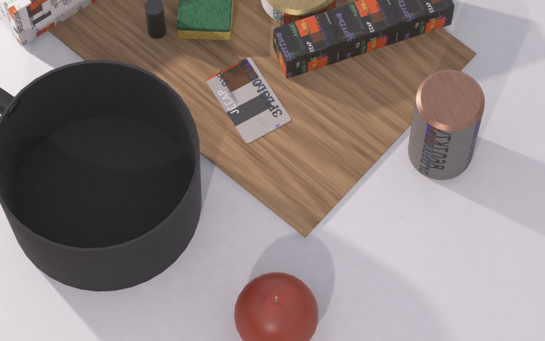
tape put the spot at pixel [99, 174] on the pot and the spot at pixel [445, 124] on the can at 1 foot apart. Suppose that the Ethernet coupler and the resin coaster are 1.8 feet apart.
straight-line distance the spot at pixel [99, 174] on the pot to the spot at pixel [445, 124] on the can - 1 foot.
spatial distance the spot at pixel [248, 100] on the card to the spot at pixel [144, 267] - 0.6 feet.
